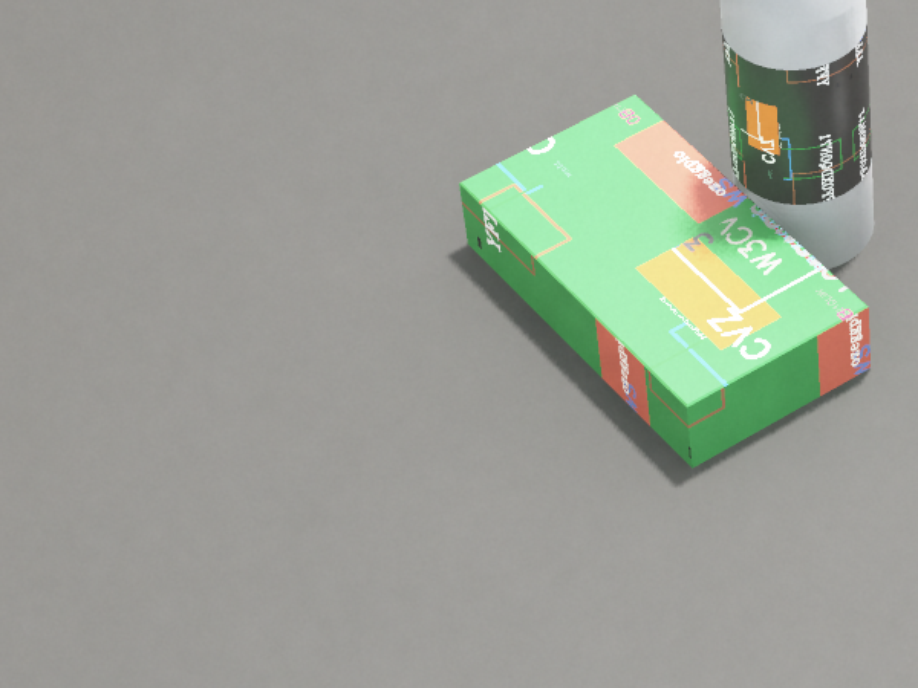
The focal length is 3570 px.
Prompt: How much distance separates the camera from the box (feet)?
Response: 4.8 ft.

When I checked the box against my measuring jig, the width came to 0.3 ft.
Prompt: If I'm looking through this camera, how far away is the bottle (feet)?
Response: 4.4 ft.

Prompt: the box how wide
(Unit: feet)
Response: 0.3 ft.

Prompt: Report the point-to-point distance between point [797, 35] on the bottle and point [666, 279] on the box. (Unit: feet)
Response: 0.4 ft.

